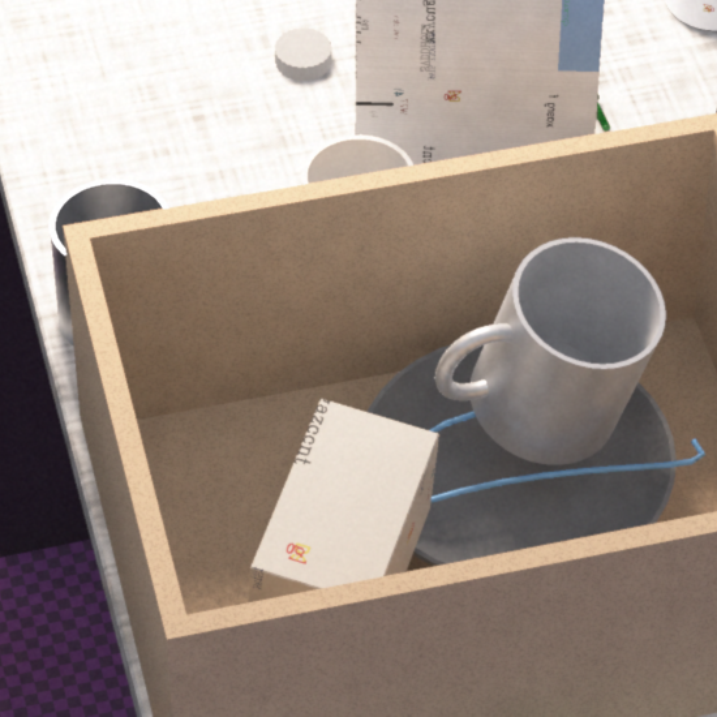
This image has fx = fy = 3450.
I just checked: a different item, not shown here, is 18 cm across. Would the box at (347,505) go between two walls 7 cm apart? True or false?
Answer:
false
